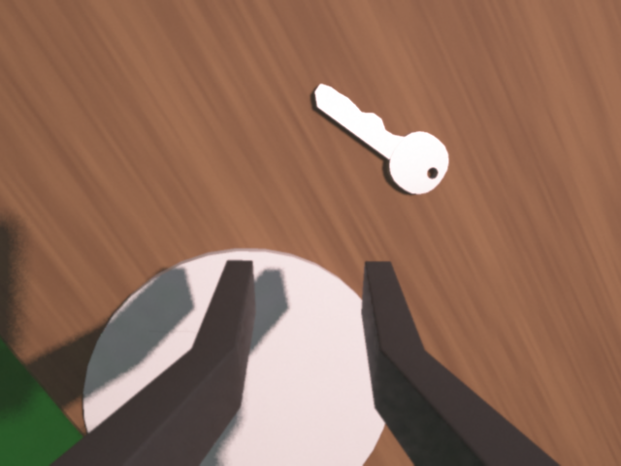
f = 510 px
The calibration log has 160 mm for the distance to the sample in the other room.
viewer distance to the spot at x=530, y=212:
176 mm.
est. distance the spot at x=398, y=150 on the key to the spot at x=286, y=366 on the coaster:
79 mm.
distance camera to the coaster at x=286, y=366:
169 mm.
